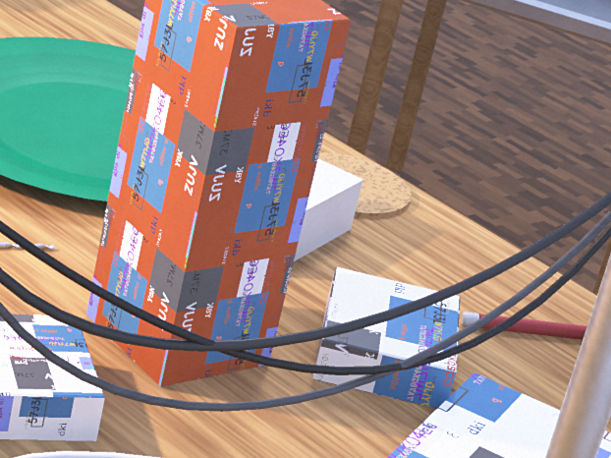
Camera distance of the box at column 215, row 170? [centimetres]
Close to 97.2 centimeters.
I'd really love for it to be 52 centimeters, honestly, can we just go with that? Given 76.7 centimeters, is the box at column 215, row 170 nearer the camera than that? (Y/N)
N
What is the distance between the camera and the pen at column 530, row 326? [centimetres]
Maybe 116.1 centimeters.
